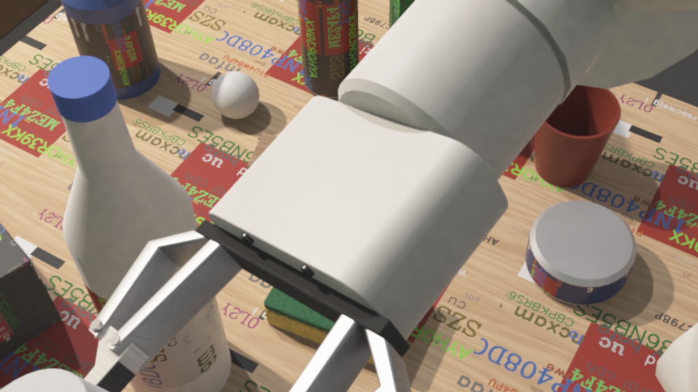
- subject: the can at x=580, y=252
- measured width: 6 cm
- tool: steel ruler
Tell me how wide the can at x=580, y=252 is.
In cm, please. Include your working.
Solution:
Real span = 6.0 cm, as given
Answer: 6.0 cm
